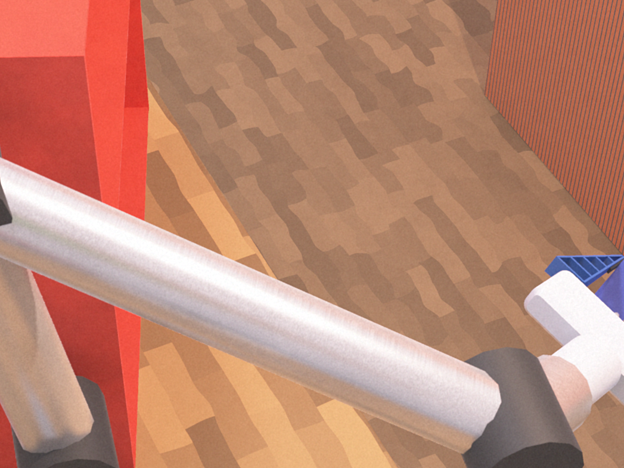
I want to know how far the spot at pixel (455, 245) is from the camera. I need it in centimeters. 275.3
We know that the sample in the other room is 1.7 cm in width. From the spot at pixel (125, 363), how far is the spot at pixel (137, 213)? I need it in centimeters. 20.4
